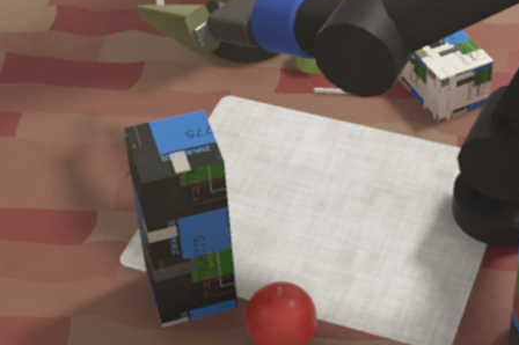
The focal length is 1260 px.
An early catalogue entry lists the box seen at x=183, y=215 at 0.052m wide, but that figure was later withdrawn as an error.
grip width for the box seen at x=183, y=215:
0.079m
